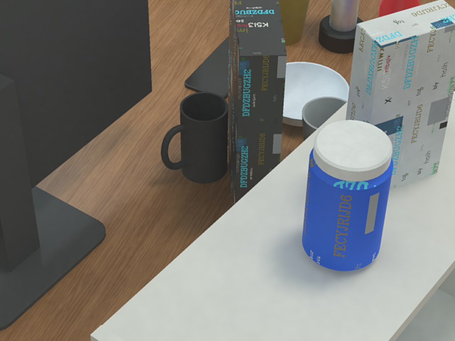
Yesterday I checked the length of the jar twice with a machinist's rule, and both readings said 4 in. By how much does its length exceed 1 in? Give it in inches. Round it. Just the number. 3
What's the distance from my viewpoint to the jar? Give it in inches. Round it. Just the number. 25
